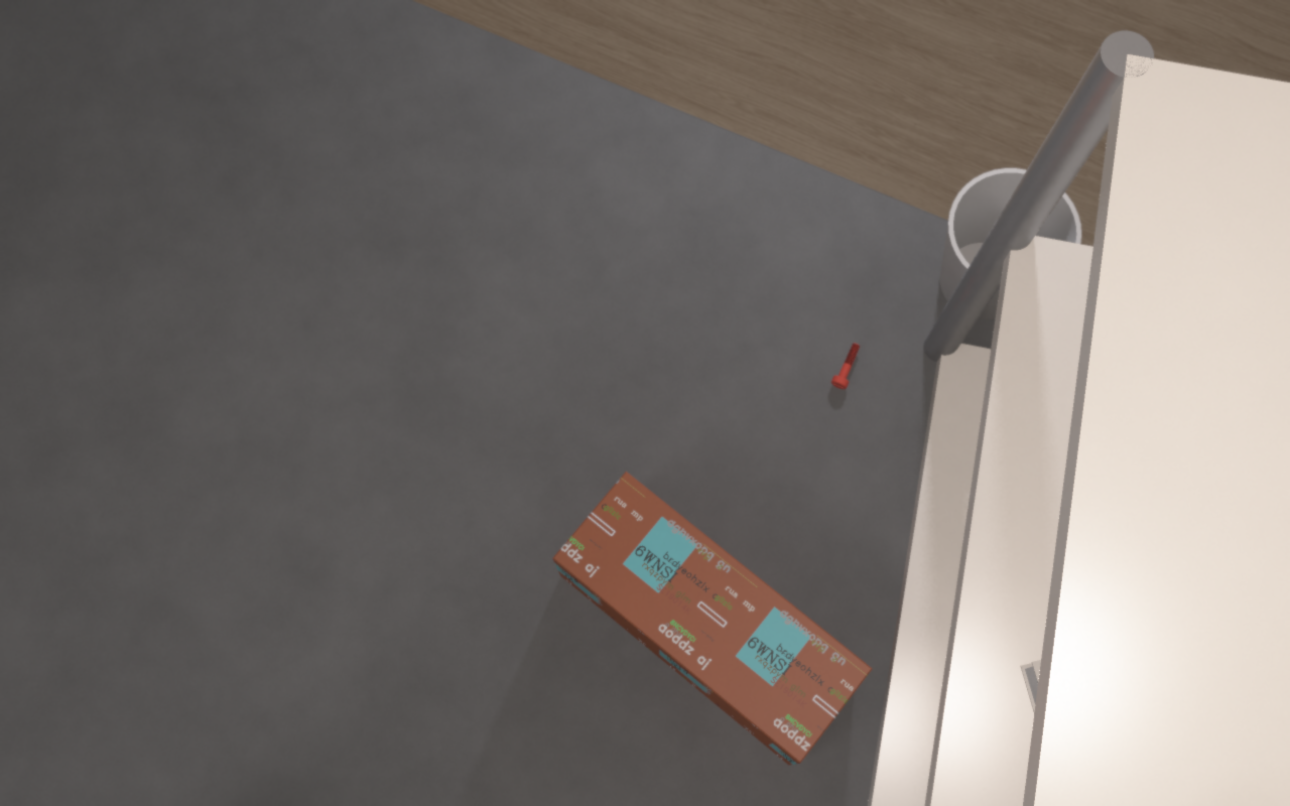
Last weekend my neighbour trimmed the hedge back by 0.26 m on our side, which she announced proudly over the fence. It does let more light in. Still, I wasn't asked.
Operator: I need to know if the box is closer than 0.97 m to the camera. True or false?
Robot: true
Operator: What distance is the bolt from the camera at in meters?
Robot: 0.91 m
